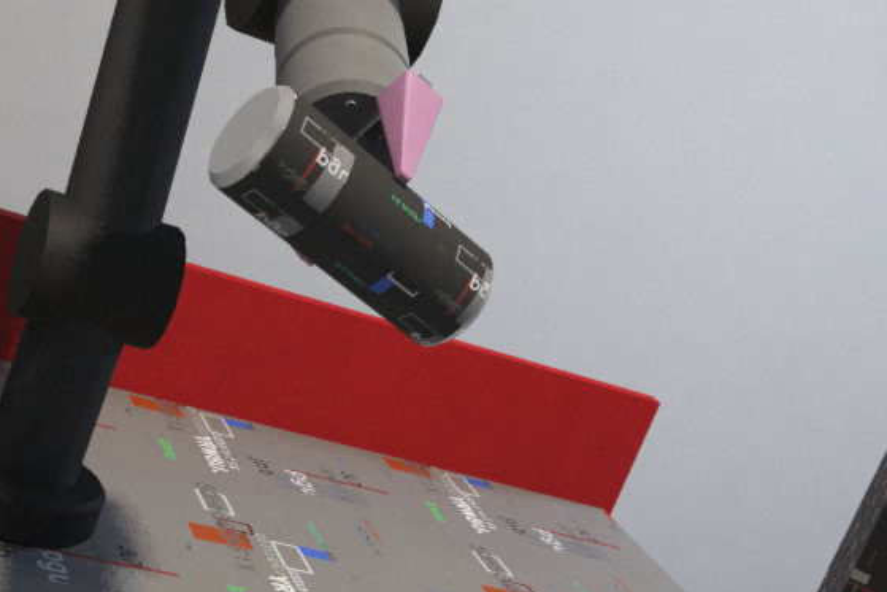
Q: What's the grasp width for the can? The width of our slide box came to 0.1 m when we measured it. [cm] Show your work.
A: Depth ≈ 68.4 cm
Opposite edges: (315, 265), (390, 172)
Apparent size = √((390 - 315)² + (265 - 172)²) = 119 px
Focal length ≈ 1570 px
Physical size = depth · apparent size / focal length = 68.4 · 119 / 1570 = 5.2 cm
